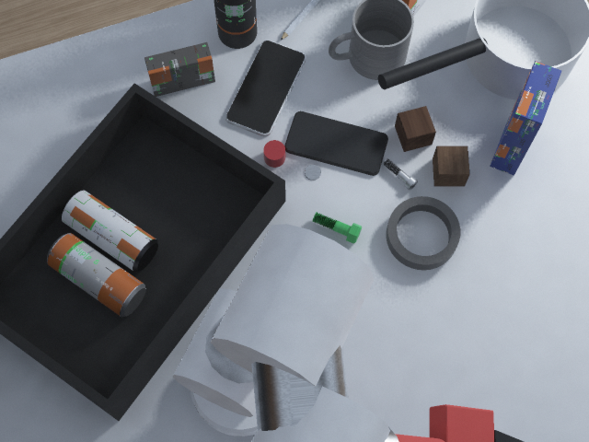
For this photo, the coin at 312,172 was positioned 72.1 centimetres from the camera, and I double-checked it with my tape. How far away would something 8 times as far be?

576.8 centimetres.

